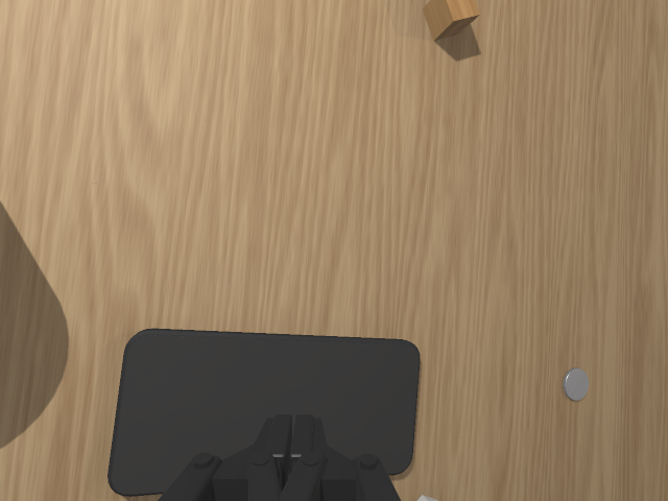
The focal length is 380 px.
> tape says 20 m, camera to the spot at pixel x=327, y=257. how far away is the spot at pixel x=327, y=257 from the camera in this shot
I think there's been a mix-up: it looks like 20.4 cm, not 20 m.
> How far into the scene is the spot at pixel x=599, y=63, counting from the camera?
It's roughly 27.6 cm from the lens.
